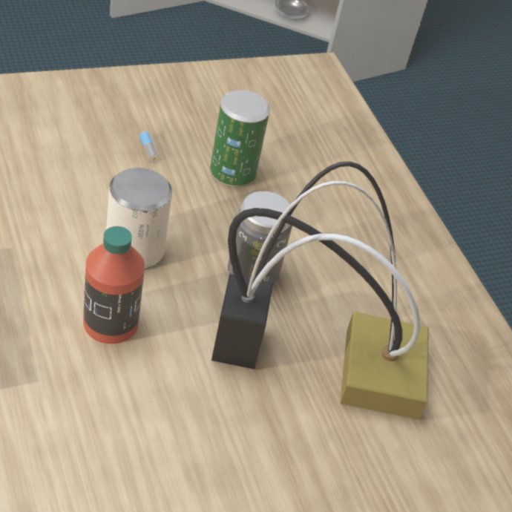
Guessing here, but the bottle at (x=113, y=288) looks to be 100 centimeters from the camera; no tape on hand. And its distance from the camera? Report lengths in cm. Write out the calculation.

True span ≈ 6.2 cm
Endpoints: (84, 283), (141, 286)
Apparent span = √((141 − 84)² + (286 − 283)²) = 57 px
Focal length ≈ 960 px
Distance = focal length × true span / apparent span = 960 × 6.2 / 57 = 104.4 cm
